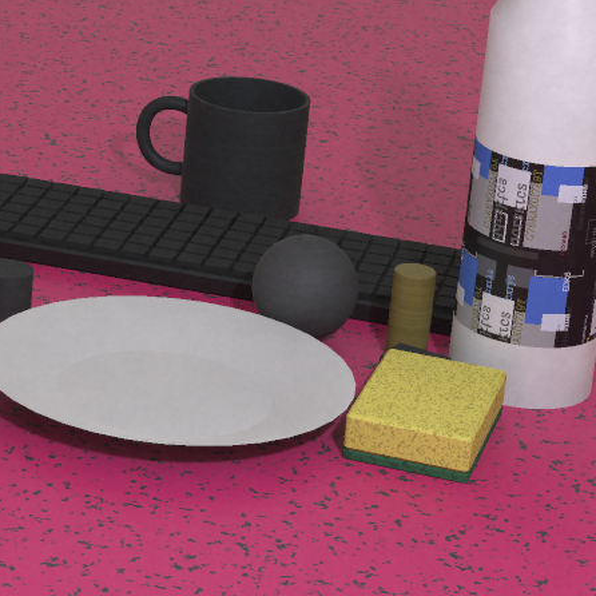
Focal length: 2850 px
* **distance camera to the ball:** 1.77 m.
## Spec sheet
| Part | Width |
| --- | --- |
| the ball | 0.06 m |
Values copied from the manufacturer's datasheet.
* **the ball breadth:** 0.06 m.
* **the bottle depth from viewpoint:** 1.54 m.
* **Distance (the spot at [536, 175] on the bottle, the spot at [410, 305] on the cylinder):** 0.12 m.
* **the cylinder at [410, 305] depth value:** 1.62 m.
